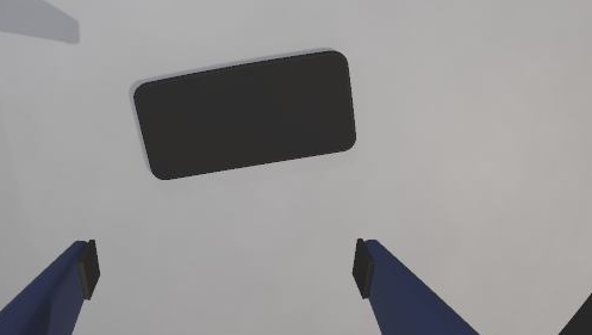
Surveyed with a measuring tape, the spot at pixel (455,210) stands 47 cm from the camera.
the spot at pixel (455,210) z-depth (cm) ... 47
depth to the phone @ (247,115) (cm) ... 40.3
